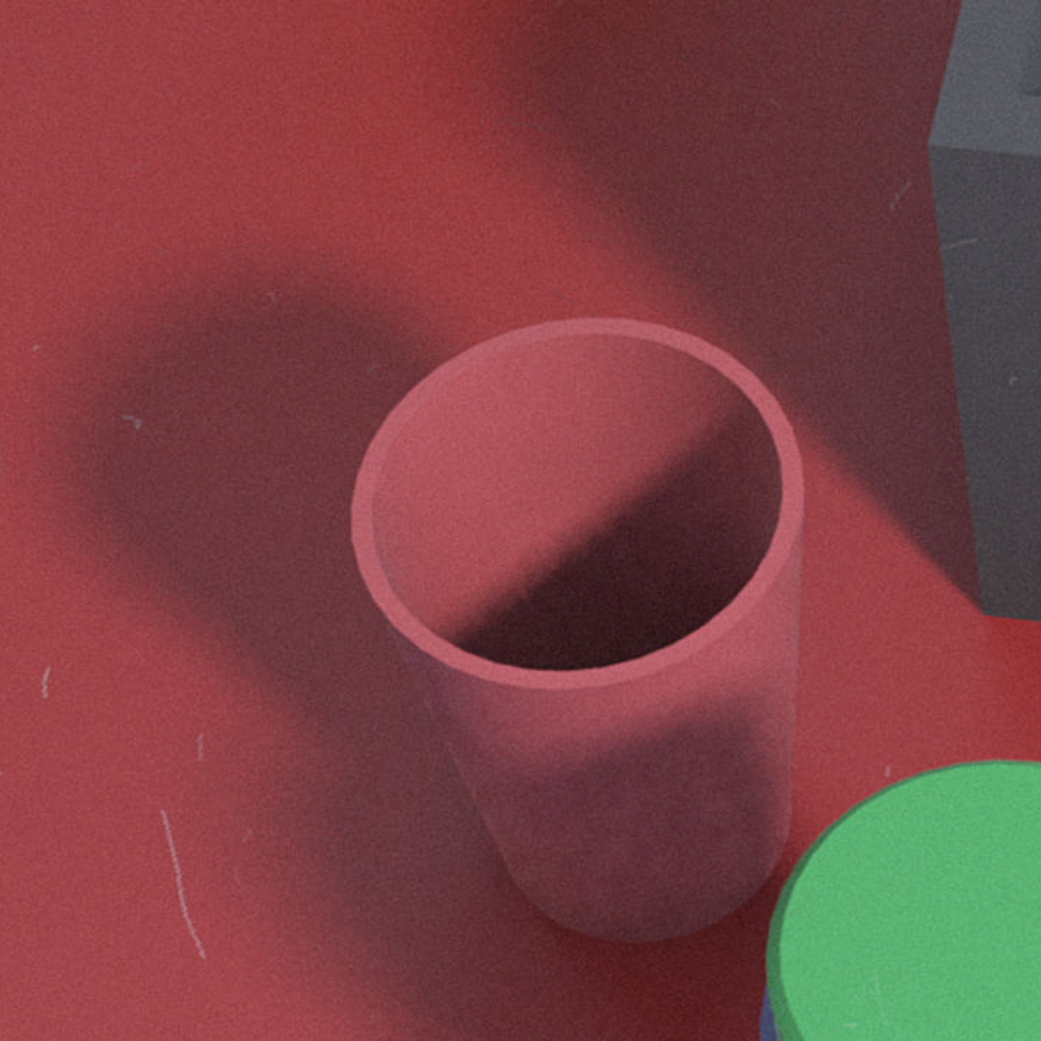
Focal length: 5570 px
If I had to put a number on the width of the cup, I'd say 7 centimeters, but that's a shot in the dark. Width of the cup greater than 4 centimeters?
yes
